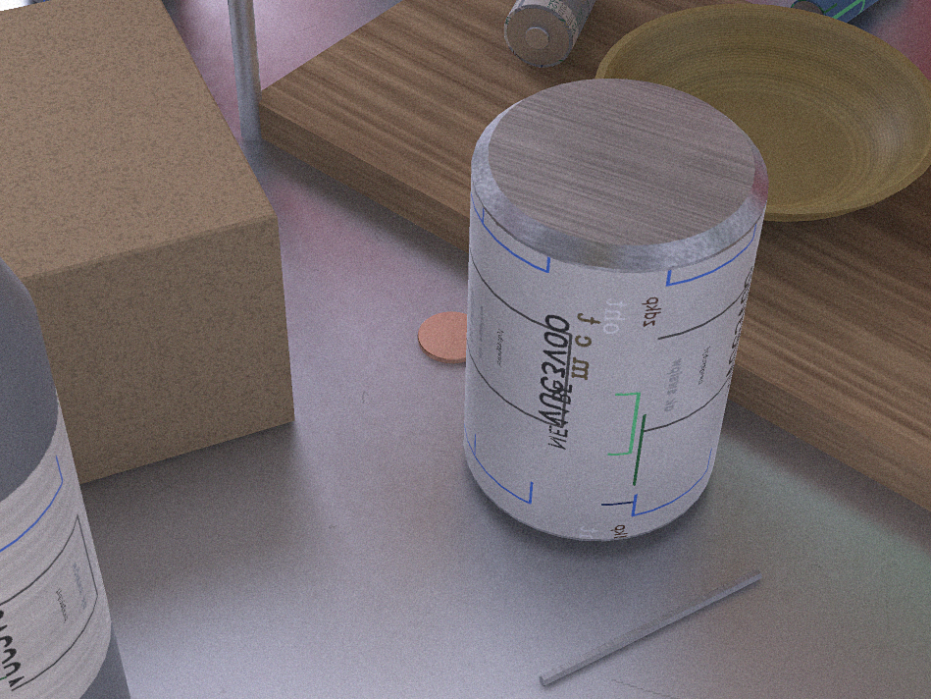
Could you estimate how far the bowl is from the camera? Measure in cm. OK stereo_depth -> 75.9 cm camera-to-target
75.9 cm.
